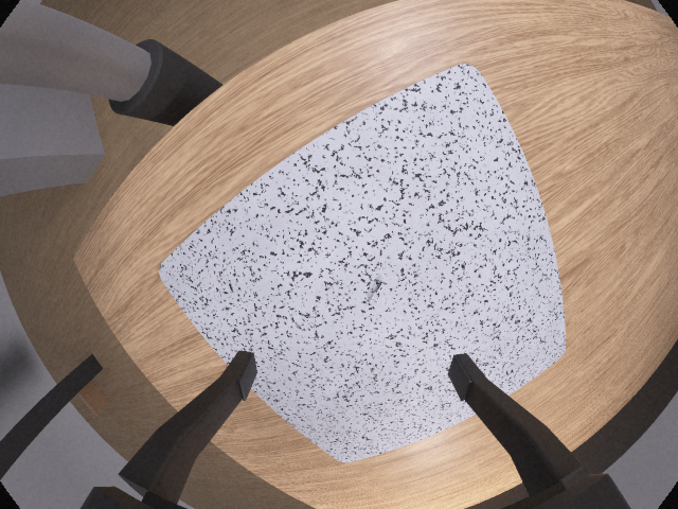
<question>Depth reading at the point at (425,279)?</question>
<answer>22.3 centimetres</answer>
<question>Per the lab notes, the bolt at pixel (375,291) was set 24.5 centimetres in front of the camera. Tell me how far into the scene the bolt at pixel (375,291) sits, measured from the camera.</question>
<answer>24.5 centimetres</answer>
